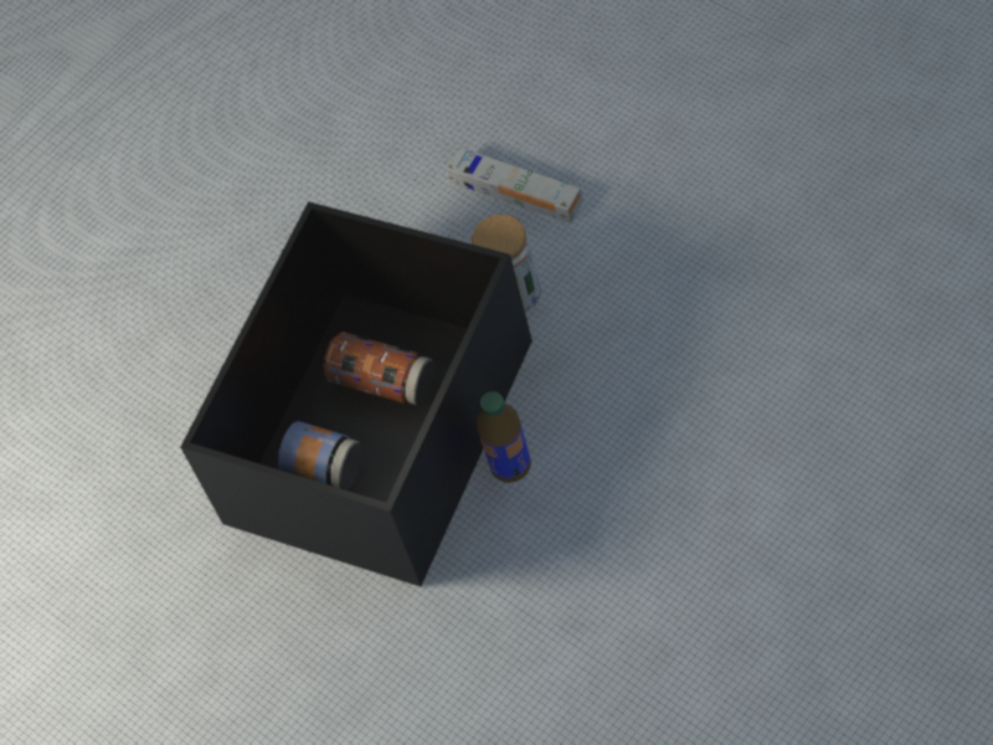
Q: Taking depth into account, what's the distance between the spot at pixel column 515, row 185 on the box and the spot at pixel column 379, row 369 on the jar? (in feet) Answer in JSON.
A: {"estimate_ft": 1.2}
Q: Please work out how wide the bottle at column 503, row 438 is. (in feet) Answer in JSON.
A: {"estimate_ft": 0.2}
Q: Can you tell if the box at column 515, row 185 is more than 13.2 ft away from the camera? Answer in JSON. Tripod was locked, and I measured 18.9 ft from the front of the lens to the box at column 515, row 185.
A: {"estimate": true}
